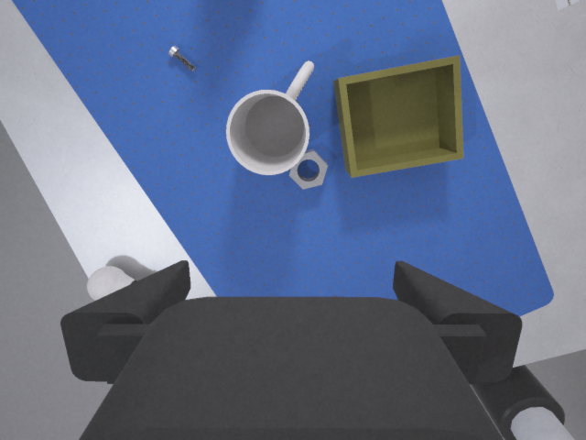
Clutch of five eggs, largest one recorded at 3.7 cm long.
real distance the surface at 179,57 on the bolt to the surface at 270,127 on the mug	11.8 cm
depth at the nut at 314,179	40.9 cm
